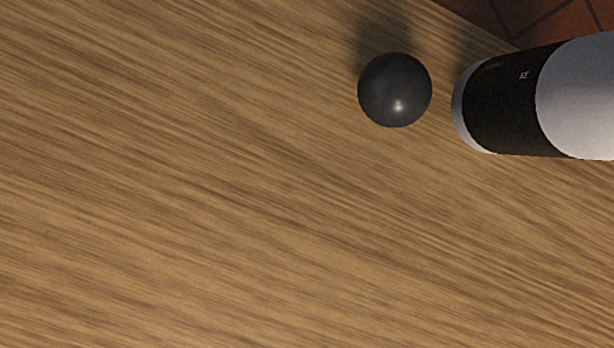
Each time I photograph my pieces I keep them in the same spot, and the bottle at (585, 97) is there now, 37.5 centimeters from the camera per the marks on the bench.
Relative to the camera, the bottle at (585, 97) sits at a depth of 37.5 centimeters.
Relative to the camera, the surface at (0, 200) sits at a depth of 47.6 centimeters.
